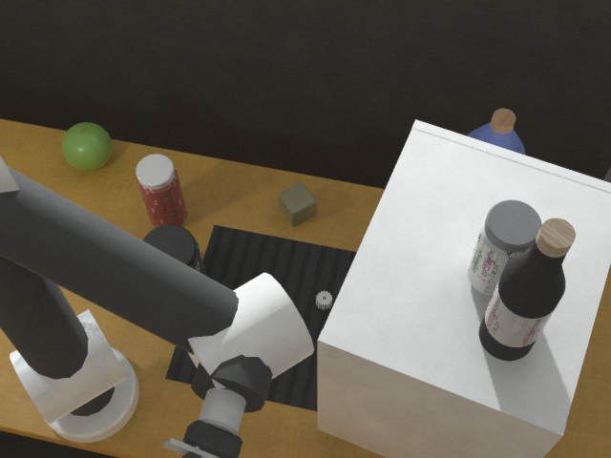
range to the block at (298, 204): 1366 mm
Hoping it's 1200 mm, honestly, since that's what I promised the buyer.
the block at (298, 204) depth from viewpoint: 1366 mm
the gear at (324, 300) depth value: 1312 mm
